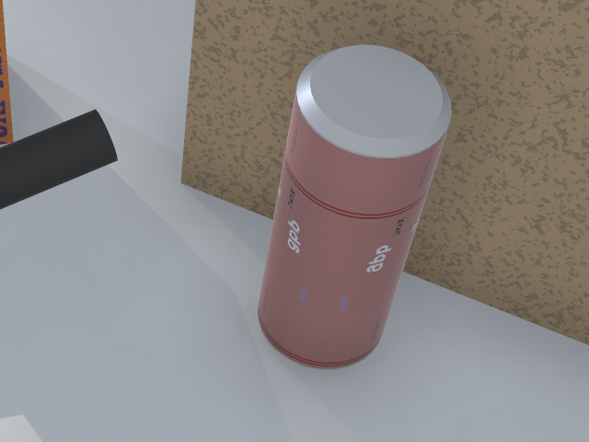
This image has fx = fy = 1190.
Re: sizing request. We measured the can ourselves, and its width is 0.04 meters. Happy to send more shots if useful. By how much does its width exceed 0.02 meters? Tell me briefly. It works out to 0.02 meters.
